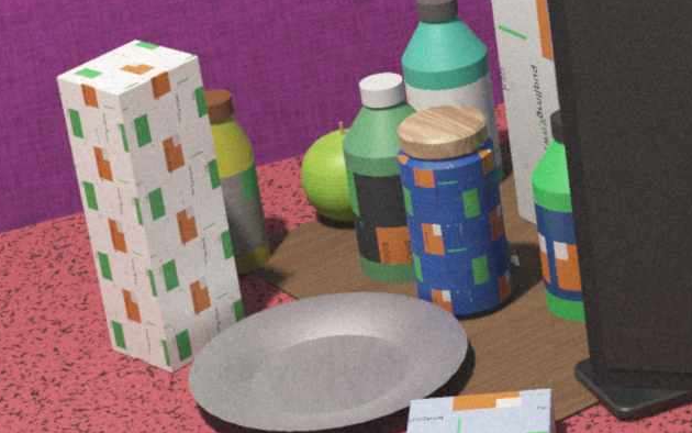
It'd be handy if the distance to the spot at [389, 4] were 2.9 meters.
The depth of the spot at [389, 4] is 2.26 meters.
